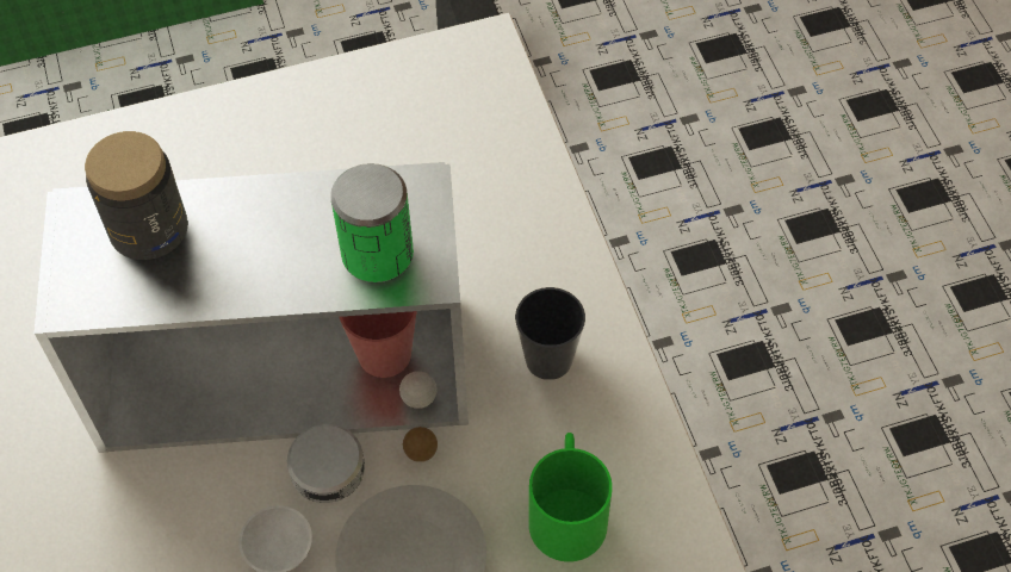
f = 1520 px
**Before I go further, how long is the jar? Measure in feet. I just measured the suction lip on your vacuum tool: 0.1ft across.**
0.4ft

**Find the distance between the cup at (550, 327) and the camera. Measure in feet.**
5.9ft

